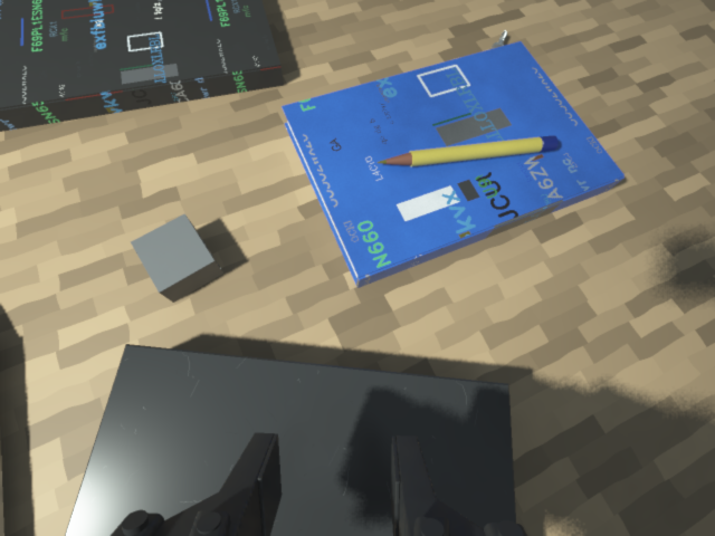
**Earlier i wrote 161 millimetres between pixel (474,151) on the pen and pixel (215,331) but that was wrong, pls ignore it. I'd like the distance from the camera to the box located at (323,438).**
approx. 147 millimetres

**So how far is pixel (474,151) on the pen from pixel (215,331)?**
approx. 171 millimetres

